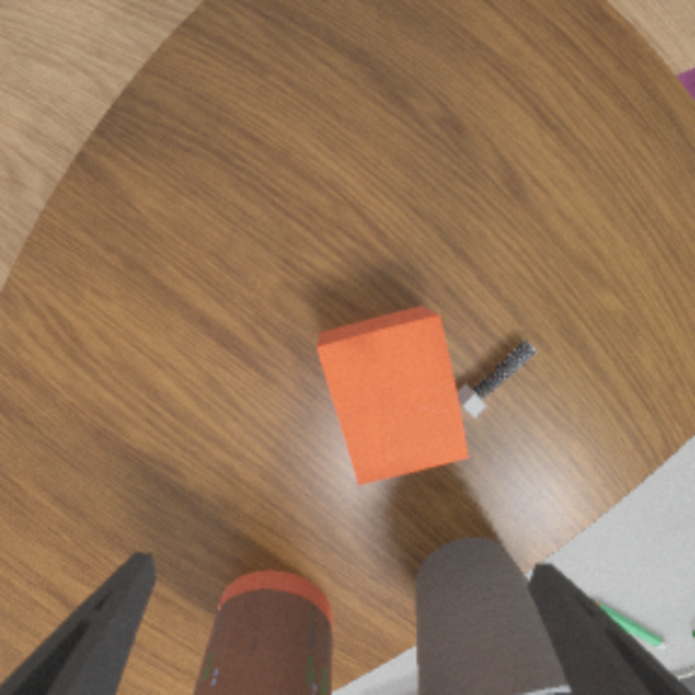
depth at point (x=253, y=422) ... 200 millimetres
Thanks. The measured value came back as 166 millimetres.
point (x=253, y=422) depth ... 166 millimetres
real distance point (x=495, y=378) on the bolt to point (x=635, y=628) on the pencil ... 173 millimetres
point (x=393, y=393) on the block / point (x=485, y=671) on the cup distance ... 85 millimetres
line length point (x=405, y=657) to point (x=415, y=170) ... 215 millimetres
